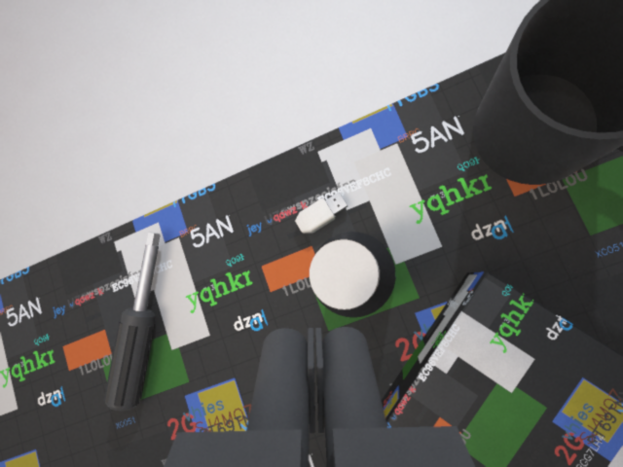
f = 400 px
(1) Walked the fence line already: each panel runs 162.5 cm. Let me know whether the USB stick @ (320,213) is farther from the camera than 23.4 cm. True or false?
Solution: true
